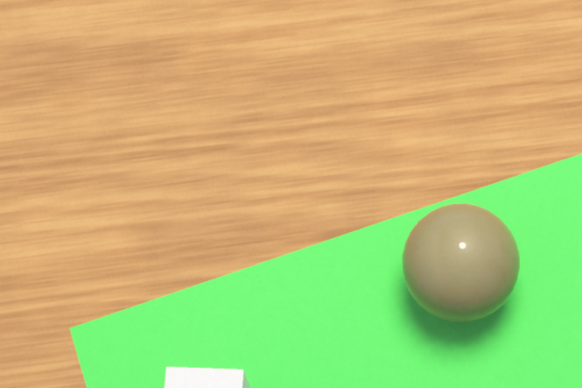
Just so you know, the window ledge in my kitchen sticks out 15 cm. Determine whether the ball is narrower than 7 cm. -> yes
